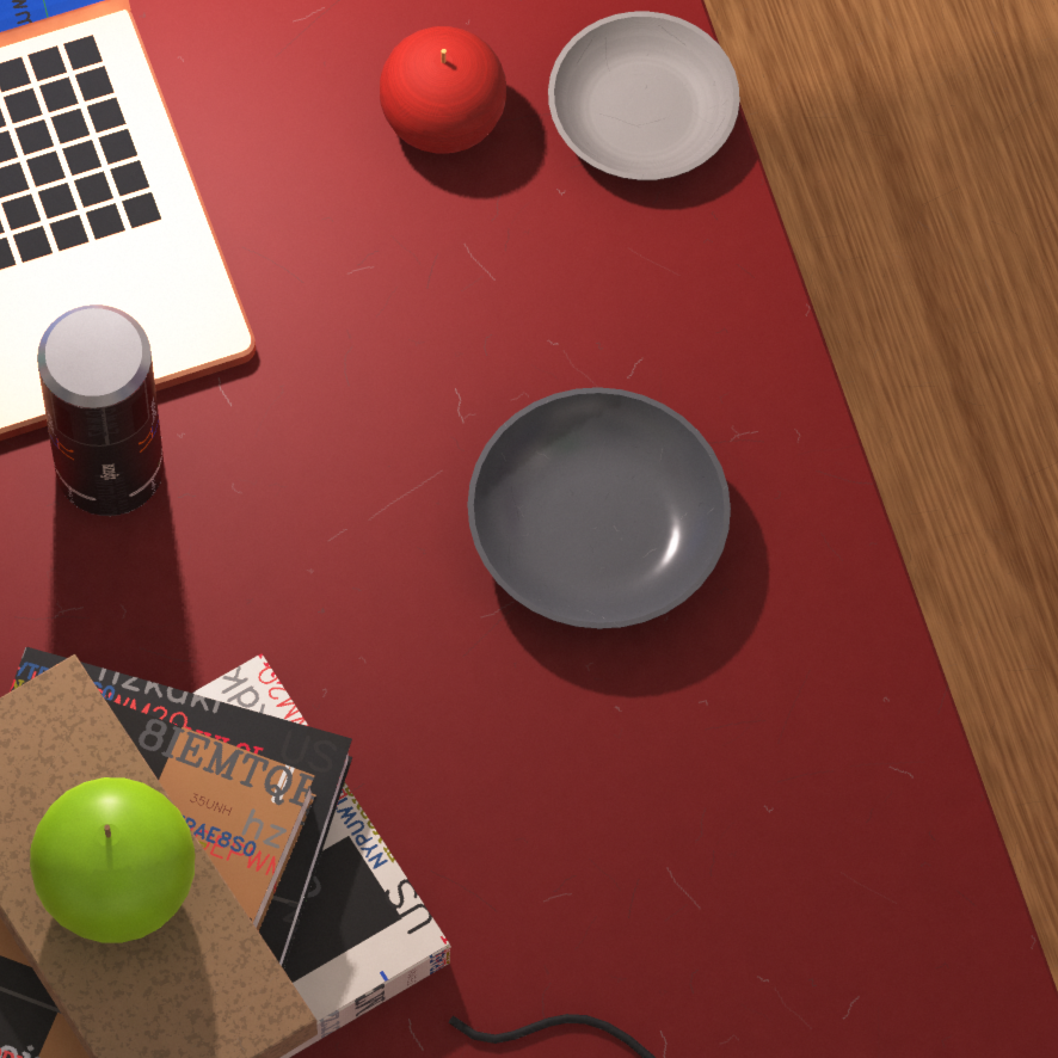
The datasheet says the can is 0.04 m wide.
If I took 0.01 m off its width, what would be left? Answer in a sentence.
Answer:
That would be 0.03 m.
